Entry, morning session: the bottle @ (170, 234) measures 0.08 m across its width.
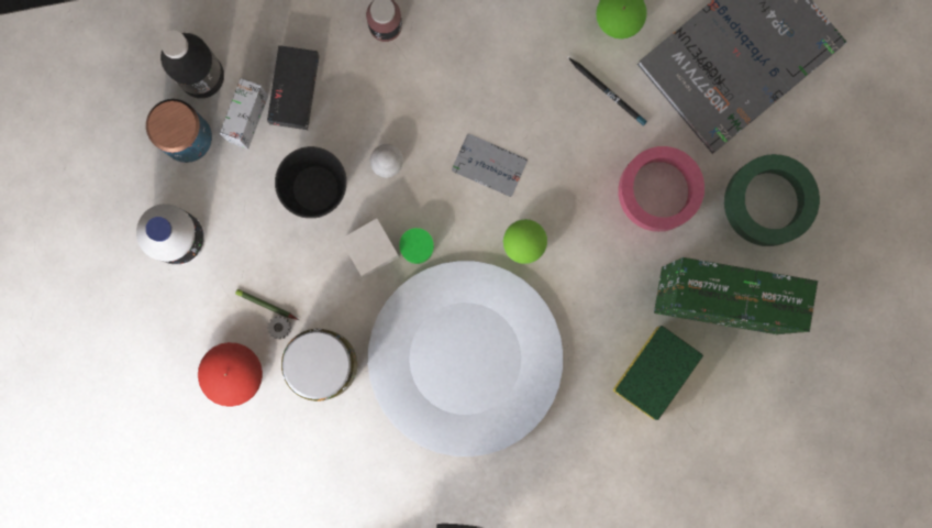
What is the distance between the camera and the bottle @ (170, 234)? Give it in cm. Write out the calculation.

True span = 8.0 cm (as stated)
Edge pixels: (158, 260), (183, 210)
Apparent span = √((183 - 158)² + (260 - 210)²) = 56 px
Focal length ≈ 1760 px
Depth = focal length × true span / apparent span = 1760 × 8.0 / 56 = 251.4 cm
